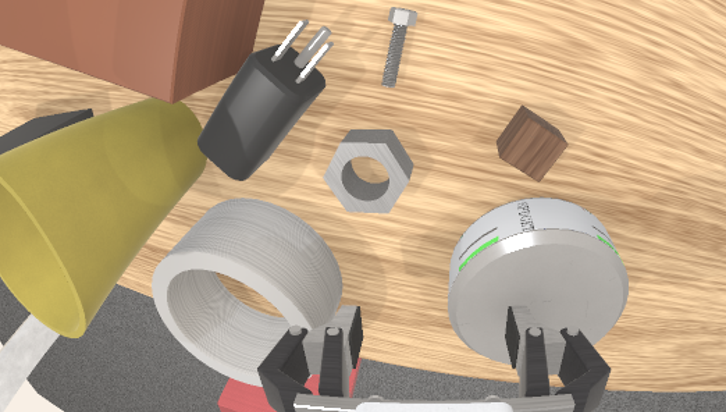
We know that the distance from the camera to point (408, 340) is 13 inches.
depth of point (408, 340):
13 inches
